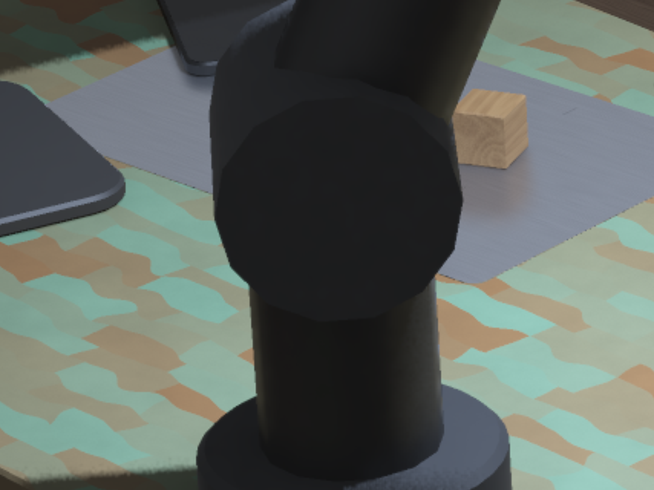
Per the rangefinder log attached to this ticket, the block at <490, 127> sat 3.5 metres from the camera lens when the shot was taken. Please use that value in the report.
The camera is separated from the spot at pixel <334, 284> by 3.03 metres.
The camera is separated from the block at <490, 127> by 3.5 metres.
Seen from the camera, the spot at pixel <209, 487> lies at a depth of 3.11 metres.
